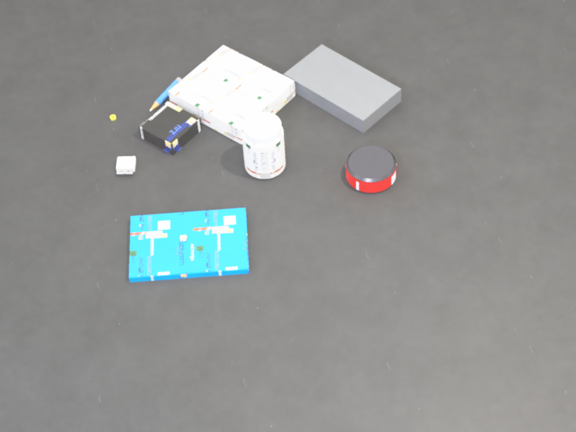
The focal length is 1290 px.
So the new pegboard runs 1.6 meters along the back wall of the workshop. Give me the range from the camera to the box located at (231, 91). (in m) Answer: Roughly 2.3 meters
